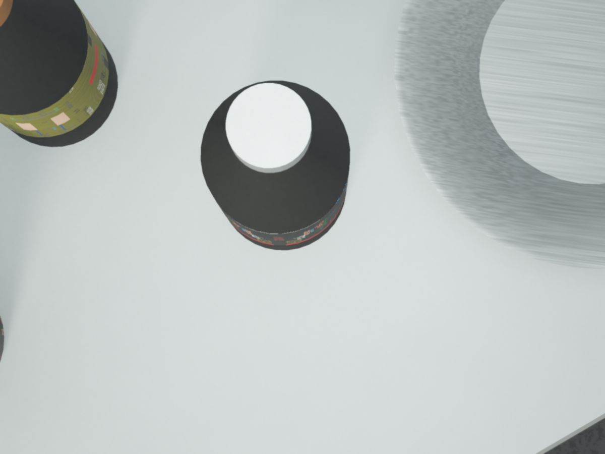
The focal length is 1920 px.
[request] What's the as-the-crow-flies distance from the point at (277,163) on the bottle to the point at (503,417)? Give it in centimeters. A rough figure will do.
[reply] The straight-line distance between the point at (277,163) on the bottle and the point at (503,417) is 27 centimetres.
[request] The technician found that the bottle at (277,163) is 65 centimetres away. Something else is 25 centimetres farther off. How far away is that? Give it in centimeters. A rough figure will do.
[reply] That would be 90 centimetres.
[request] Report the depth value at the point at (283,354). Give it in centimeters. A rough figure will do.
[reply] Relative to the camera, the point at (283,354) sits at a depth of 87 centimetres.
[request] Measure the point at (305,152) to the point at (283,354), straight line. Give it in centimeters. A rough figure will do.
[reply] Straight-line distance, the point at (305,152) to the point at (283,354): 22 centimetres.
